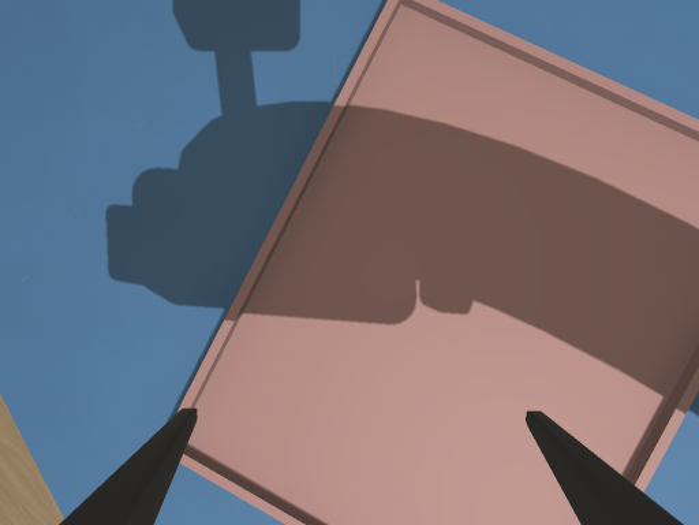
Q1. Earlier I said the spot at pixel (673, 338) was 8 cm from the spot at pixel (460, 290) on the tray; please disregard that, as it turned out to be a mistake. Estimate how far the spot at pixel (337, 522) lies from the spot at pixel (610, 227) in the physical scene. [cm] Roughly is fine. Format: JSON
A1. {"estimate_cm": 19}

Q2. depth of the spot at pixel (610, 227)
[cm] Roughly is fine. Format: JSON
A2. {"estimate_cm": 22}

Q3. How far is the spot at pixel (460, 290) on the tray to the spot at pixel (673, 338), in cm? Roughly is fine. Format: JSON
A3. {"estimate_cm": 10}

